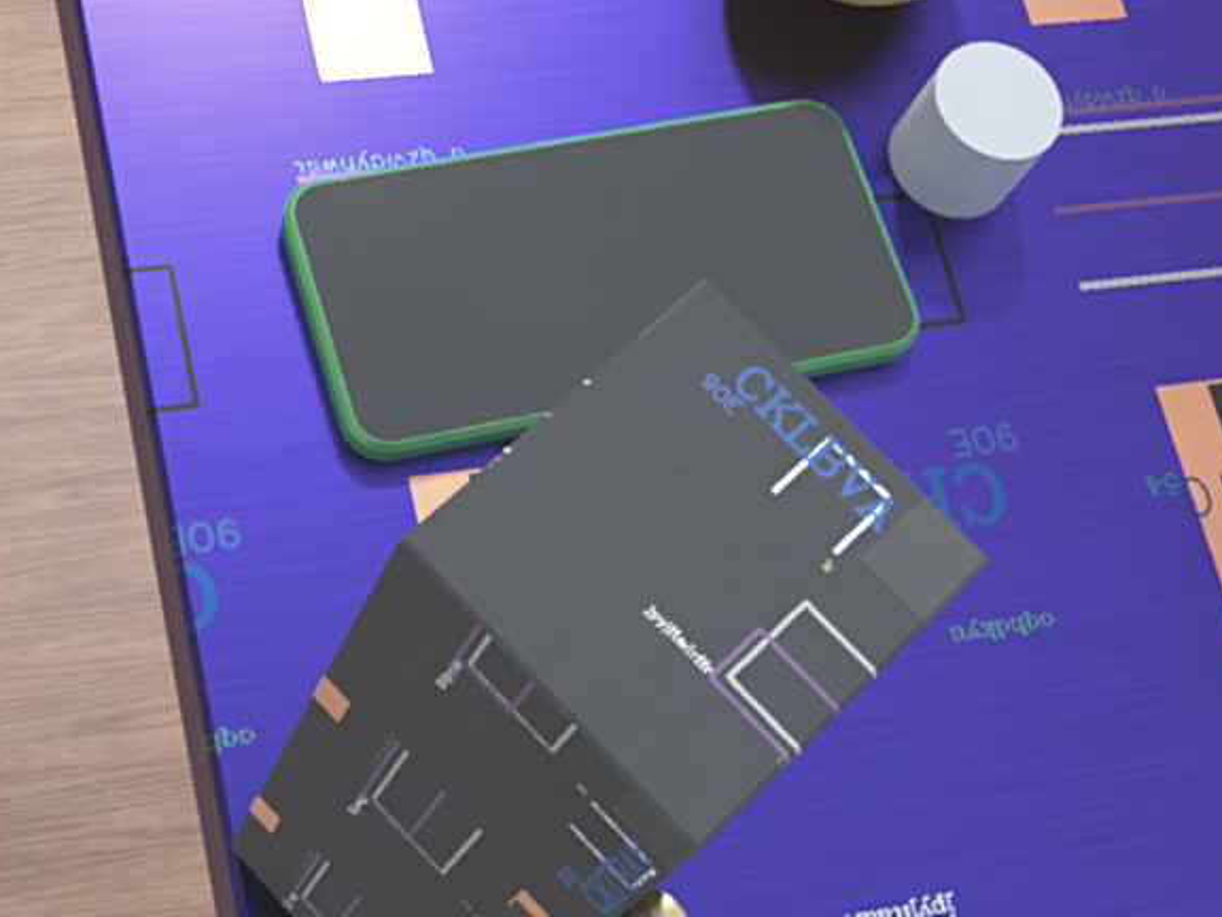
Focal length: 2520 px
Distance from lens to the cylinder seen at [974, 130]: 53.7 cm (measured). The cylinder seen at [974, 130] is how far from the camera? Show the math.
Distance ≈ 53.7 cm (given)
There's nothing to calculate: the depth is 53.7 cm.
